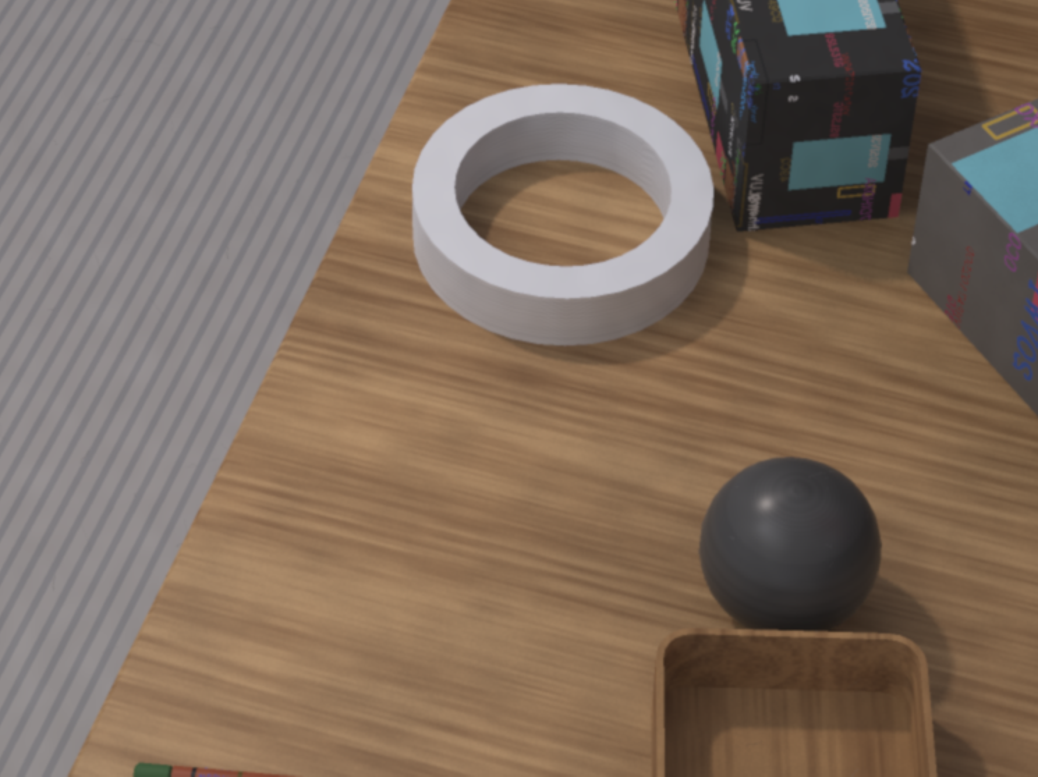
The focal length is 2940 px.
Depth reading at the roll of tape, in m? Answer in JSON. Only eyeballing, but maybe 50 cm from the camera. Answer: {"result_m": 0.995}
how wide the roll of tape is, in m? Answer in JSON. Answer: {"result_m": 0.103}
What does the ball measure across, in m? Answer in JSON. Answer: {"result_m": 0.056}
